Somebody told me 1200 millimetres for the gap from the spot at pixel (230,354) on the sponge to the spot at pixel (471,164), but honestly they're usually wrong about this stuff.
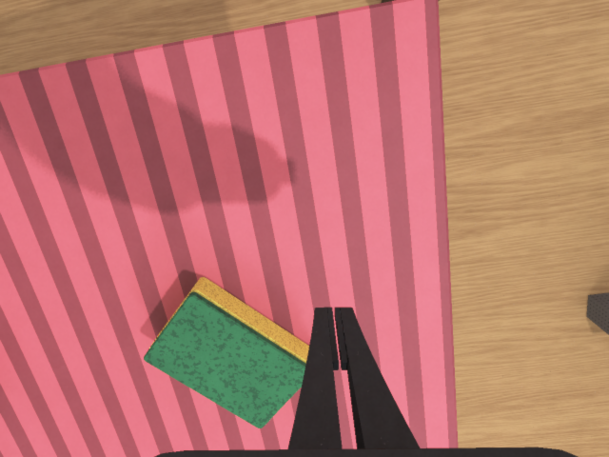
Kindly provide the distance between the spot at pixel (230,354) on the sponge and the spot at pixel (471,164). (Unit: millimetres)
approximately 1002 millimetres

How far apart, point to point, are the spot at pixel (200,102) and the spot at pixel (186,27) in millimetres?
approximately 900 millimetres

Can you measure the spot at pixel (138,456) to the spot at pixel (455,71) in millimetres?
approximately 1051 millimetres

